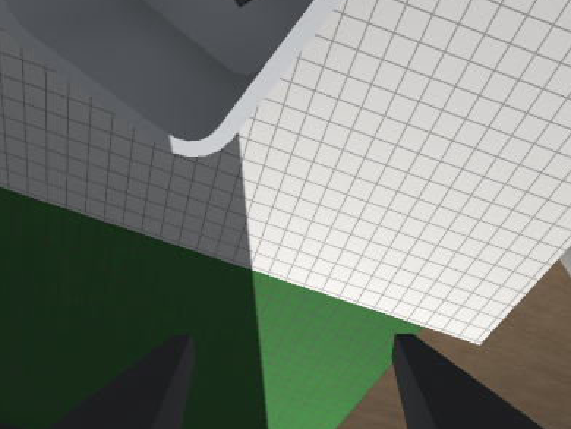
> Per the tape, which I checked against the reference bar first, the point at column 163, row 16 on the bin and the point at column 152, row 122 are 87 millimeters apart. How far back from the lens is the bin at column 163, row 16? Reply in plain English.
The camera is 193 millimeters from the bin at column 163, row 16.
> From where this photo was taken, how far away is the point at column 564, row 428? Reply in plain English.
1742 millimeters from the camera.
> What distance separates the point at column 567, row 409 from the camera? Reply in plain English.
The depth is 1673 millimeters.
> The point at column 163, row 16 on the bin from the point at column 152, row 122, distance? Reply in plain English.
It's 87 millimeters.
